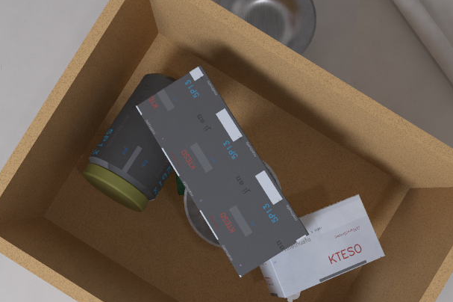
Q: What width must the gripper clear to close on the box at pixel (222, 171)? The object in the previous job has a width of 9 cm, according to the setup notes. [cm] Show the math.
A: Distance ≈ 58.5 cm
Edge pixels: (188, 191), (254, 149)
Apparent size = sqrt((254 - 188)^2 + (191 - 149)^2) = 78 px
Focal length ≈ 620 px
Physical size = distance * apparent size / focal length = 58.5 * 78 / 620 = 7.4 cm
